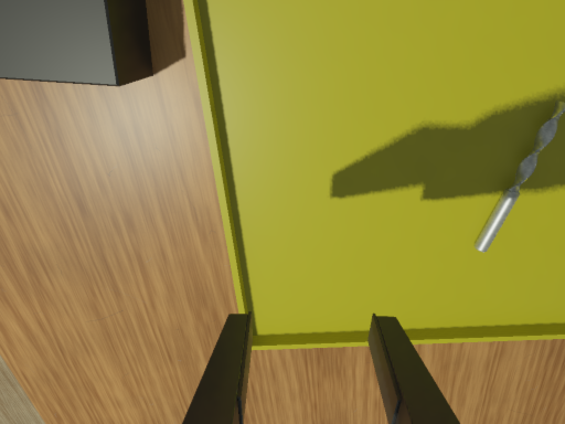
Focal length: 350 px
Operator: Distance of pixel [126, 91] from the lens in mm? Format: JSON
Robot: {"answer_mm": 177}
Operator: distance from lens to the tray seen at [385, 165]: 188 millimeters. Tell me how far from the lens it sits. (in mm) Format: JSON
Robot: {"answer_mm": 188}
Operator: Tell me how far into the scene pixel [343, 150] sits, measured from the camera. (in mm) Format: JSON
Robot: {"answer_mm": 185}
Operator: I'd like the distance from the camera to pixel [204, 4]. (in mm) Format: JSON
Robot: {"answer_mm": 156}
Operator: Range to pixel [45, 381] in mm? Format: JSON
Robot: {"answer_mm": 280}
